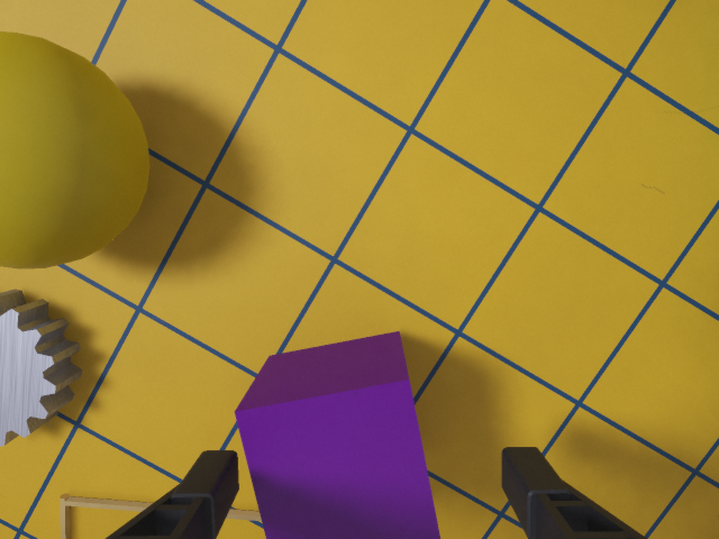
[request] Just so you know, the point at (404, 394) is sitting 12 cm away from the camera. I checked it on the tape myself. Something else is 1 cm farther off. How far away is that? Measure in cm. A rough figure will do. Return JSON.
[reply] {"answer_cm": 13}
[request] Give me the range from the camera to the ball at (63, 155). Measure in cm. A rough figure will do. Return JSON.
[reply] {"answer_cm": 11}
